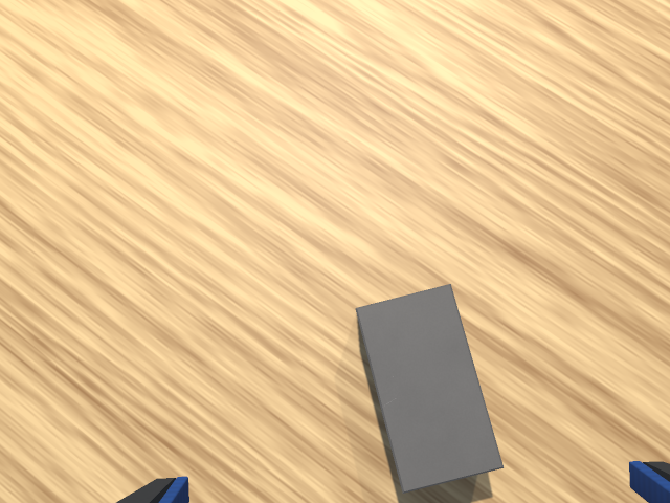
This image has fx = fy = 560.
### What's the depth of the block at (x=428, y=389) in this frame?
260 mm.

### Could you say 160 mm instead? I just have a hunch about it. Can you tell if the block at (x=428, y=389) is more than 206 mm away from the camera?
Yep.

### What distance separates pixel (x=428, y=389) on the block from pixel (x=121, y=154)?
222 mm.

